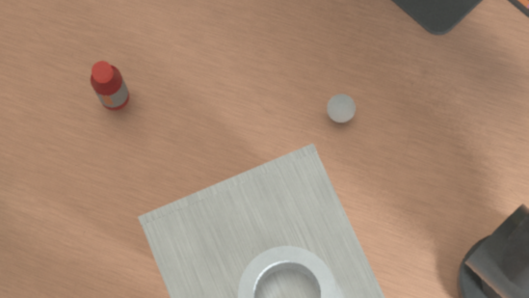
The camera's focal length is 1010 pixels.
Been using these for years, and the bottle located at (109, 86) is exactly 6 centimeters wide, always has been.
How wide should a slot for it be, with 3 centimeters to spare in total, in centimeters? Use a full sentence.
That would be 9 centimeters.
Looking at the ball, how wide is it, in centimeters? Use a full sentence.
The width across the ball works out to 5.6 centimeters.
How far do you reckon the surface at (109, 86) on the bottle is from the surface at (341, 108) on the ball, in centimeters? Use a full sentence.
The surface at (109, 86) on the bottle and the surface at (341, 108) on the ball are 46.9 centimeters apart.
